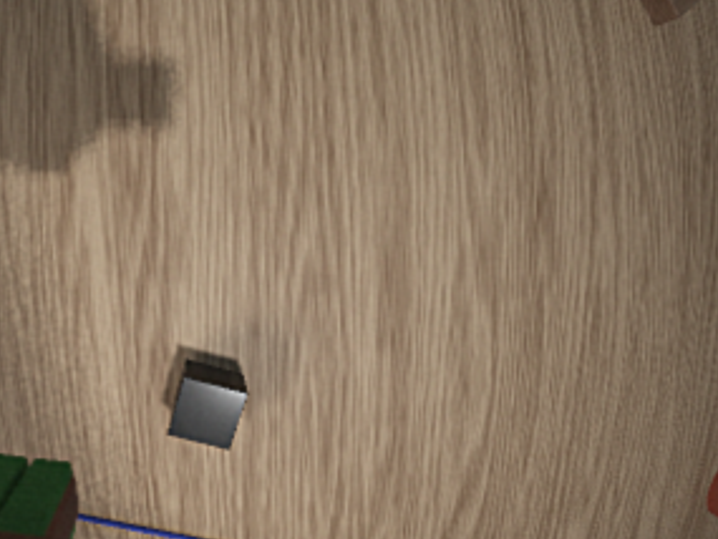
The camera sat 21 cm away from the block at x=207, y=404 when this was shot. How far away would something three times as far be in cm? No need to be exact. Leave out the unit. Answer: 63
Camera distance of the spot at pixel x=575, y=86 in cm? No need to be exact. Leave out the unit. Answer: 26
